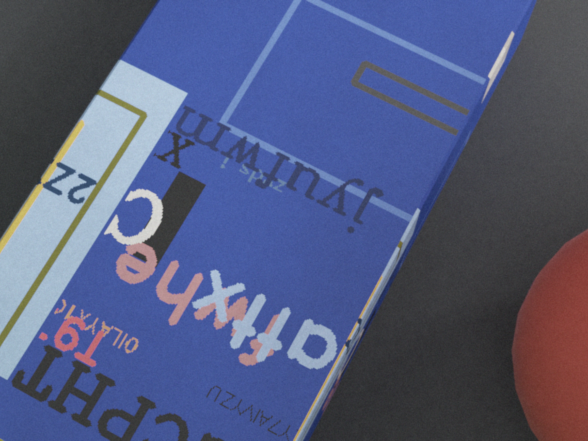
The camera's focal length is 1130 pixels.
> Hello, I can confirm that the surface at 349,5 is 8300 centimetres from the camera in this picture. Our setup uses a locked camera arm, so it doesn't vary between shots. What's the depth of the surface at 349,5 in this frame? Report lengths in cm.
About 29.8 centimetres, going by the photo. Is 8300 centimetres a typo?
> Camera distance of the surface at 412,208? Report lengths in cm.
27.9 centimetres
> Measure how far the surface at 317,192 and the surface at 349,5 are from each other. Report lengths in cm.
5.3 centimetres
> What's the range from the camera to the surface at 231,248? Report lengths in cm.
27.6 centimetres
